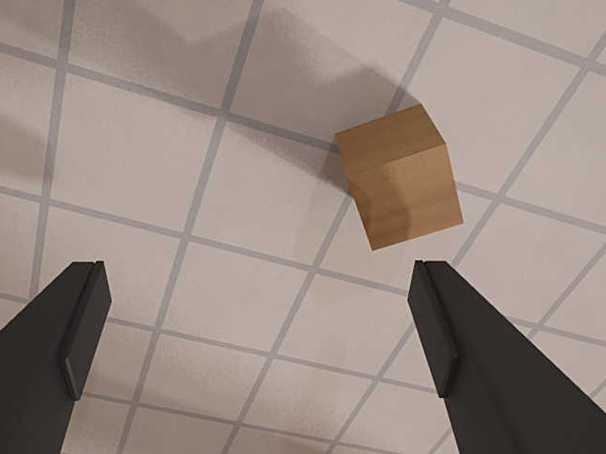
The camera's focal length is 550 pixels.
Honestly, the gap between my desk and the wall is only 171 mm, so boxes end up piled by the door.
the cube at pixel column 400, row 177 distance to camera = 138 mm.
